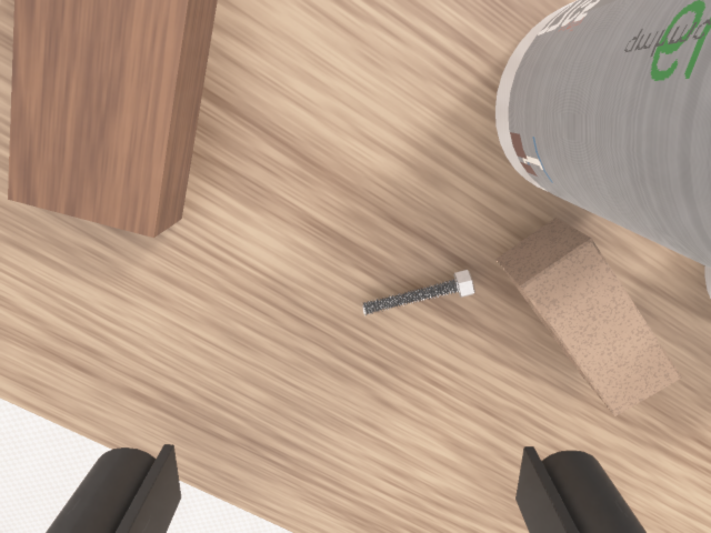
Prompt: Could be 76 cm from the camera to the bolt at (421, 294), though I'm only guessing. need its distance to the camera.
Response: 18 cm.

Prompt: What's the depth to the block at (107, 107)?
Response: It's 14 cm away.

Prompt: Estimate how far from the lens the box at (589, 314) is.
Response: It's about 16 cm away.

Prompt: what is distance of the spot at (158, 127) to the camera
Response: About 14 cm from the camera.

